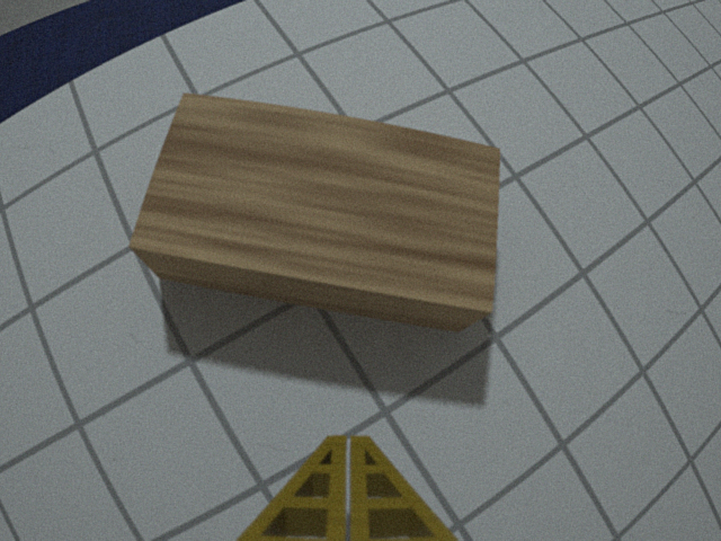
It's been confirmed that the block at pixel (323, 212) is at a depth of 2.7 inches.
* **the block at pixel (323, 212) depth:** 2.7 inches
